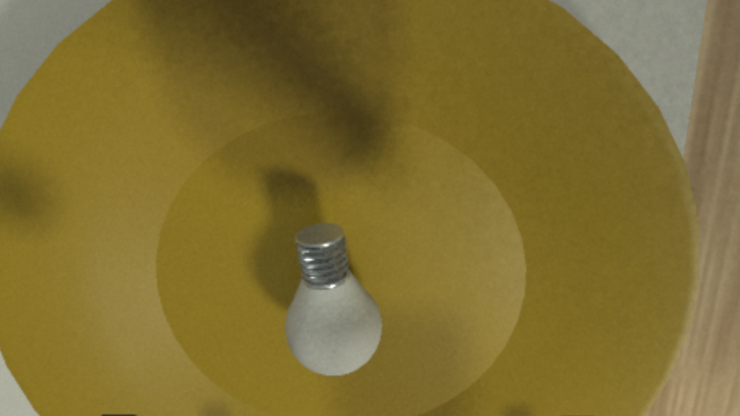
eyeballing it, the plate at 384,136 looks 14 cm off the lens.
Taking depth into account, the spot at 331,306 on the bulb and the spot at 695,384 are 13.8 cm apart.
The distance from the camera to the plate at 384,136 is 16.9 cm.
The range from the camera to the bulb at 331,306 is 16.5 cm.
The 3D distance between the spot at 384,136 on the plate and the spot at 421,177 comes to 1.6 cm.
